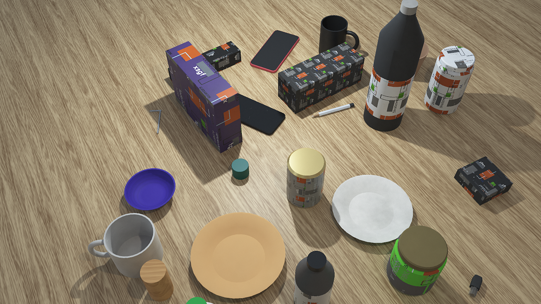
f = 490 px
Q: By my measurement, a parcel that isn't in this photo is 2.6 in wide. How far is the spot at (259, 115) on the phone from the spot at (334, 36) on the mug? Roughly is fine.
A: about 11 in
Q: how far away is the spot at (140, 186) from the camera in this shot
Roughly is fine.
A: about 41 in
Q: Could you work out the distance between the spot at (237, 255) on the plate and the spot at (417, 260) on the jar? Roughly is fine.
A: about 13 in
